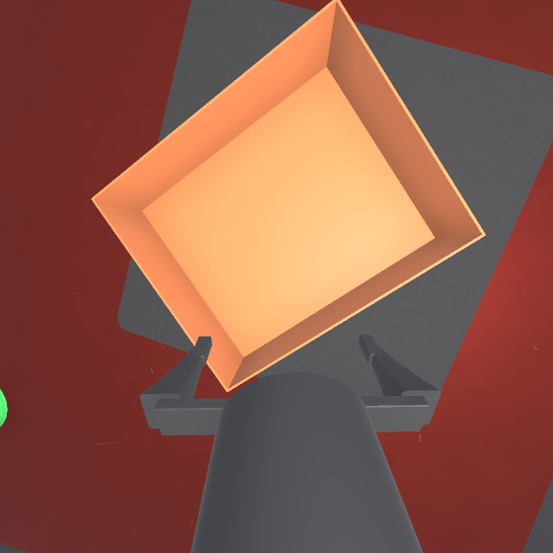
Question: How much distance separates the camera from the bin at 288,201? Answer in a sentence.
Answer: It's roughly 282 millimetres from the lens.

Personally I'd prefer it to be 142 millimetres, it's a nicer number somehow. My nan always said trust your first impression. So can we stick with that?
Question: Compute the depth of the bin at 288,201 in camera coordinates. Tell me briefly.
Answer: 282 millimetres or so.

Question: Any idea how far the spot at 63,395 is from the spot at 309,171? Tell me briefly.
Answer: About 443 millimetres, straight-line.

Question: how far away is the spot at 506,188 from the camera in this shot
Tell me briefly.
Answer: Roughly 263 millimetres from the viewpoint.

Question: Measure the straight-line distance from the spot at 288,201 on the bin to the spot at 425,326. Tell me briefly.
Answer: Looks like 213 millimetres.

